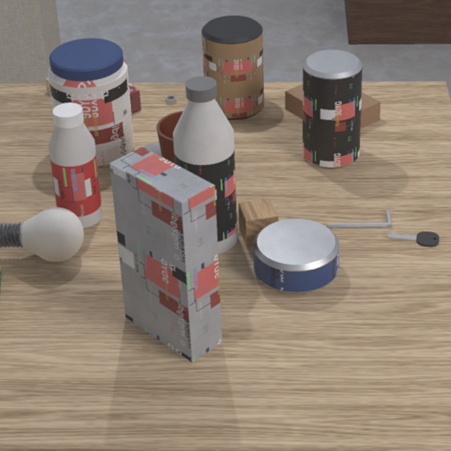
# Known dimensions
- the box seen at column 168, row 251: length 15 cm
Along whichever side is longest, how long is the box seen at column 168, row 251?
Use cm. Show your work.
Real size = 15.0 cm (as stated)
No estimate is needed, so the answer is 15.0 cm.
